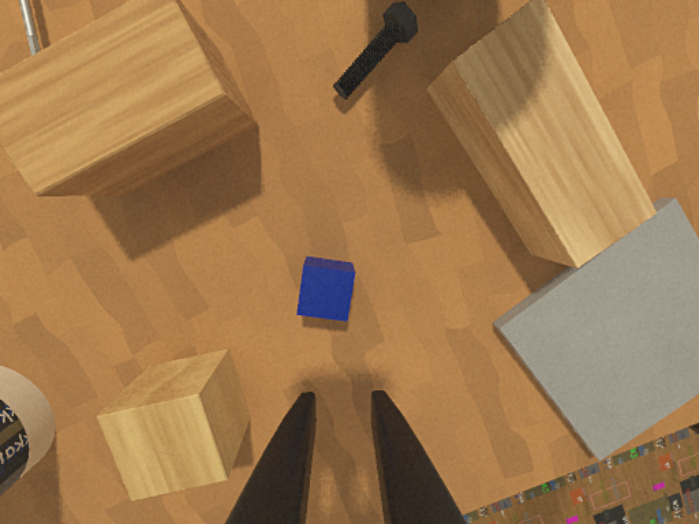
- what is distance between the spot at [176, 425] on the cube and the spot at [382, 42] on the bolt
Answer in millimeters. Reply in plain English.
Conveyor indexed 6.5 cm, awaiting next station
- My estimate is 166 millimetres.
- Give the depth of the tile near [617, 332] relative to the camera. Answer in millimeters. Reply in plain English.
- The depth is 166 millimetres.
